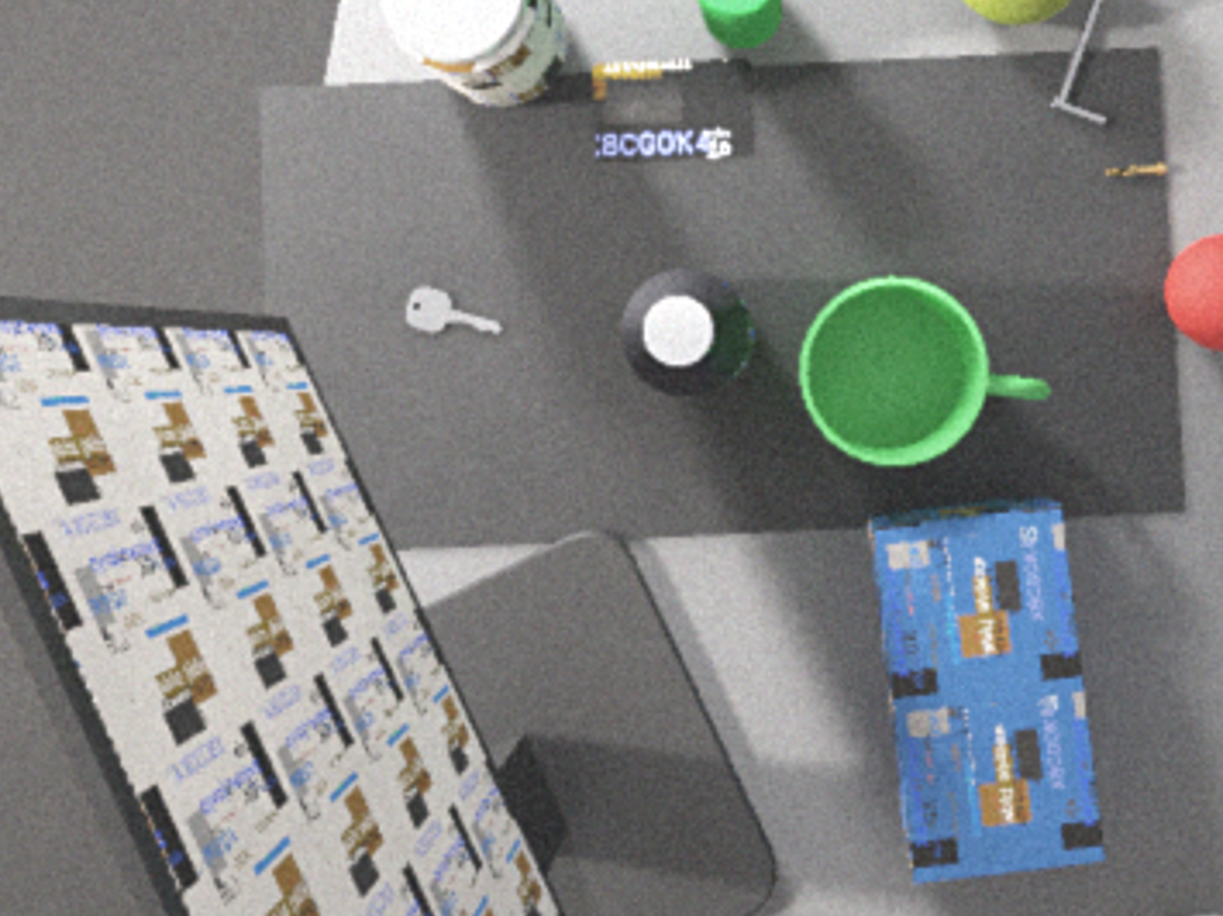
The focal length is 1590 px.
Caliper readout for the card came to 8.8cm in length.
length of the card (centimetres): 8.8
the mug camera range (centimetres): 91
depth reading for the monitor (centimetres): 60.1
